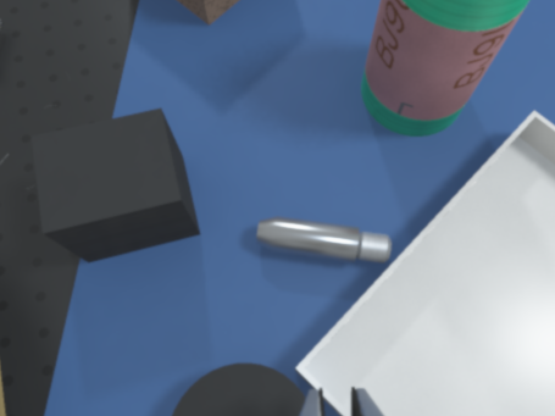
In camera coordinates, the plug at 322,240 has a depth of 19.4 centimeters.
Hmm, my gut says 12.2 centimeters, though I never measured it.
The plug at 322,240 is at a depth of 19.4 centimeters.
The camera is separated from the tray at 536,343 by 18.9 centimeters.
